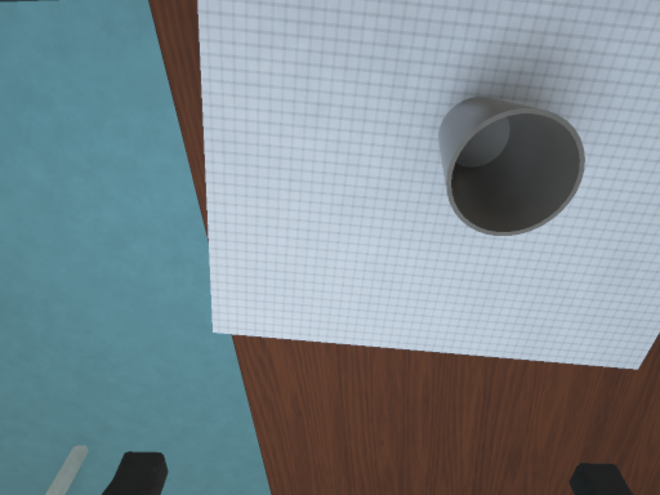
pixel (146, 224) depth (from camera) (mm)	1233
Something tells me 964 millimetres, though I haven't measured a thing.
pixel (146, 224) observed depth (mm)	1233
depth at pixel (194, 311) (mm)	1376
